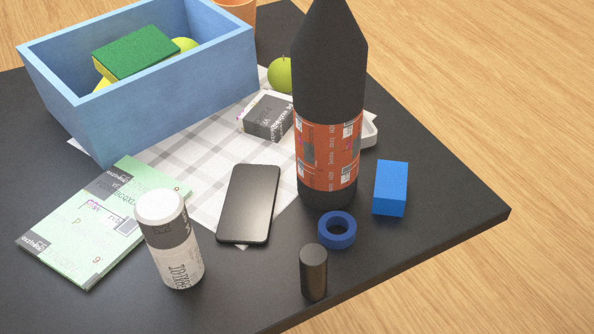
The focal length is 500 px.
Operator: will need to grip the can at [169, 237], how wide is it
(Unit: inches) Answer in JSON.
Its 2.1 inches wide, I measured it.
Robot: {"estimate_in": 2.1}
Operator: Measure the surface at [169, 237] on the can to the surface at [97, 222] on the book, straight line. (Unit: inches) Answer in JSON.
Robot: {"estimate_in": 8.2}
